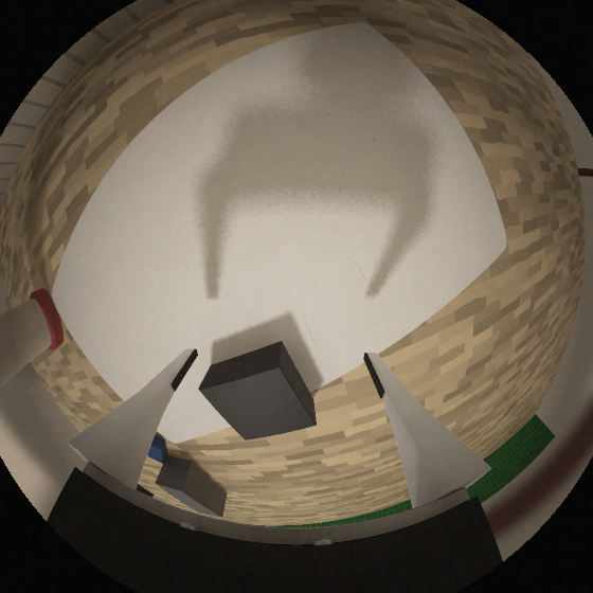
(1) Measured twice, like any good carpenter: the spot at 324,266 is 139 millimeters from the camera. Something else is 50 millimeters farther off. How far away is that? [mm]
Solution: 189 millimeters
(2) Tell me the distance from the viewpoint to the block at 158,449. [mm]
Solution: 191 millimeters
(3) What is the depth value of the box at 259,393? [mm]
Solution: 132 millimeters
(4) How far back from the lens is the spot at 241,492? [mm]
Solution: 267 millimeters
